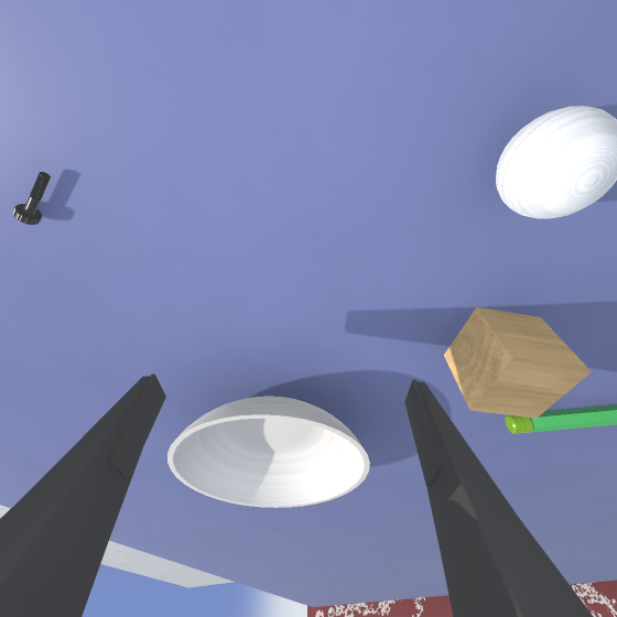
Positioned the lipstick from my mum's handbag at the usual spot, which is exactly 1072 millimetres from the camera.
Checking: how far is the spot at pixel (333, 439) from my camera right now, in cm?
19
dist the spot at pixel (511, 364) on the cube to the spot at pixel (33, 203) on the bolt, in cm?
17.7
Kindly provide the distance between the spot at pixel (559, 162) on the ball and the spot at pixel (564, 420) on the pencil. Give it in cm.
17
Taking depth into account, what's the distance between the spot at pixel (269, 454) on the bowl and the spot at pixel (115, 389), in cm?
10.7
